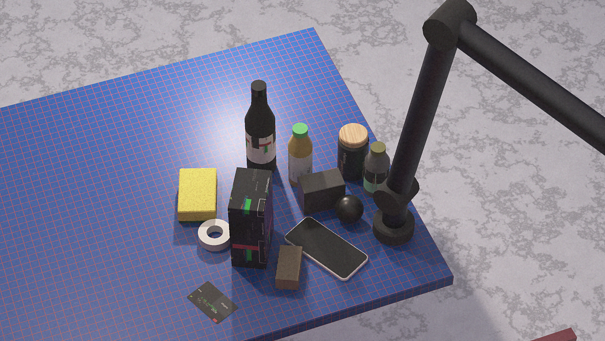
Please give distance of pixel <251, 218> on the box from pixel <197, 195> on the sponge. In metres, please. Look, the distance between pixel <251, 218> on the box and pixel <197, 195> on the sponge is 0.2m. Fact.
Using the given value, 0.2m.
